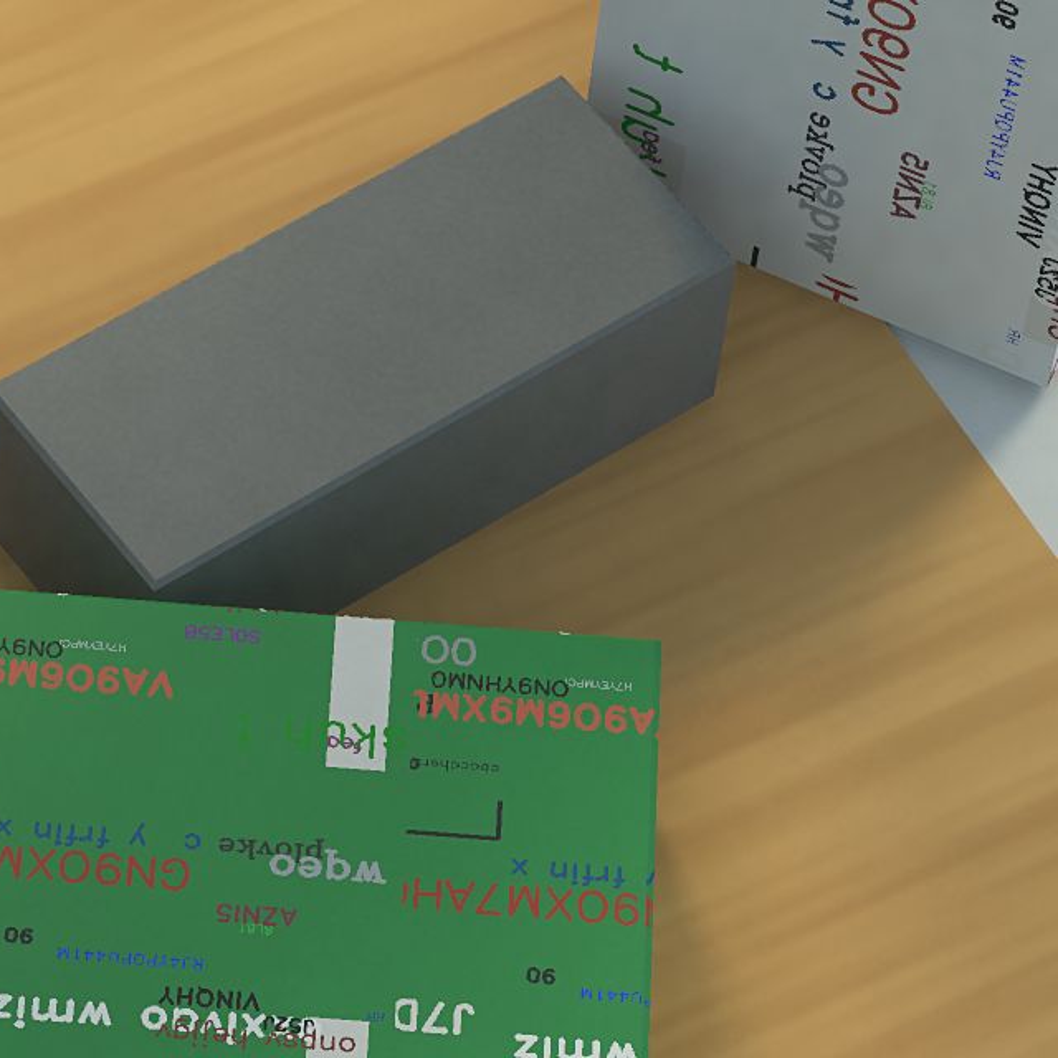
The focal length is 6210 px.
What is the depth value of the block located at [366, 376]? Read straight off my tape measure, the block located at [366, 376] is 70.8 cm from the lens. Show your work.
Depth ≈ 70.8 cm (your figure)
So the depth is 70.8 cm.
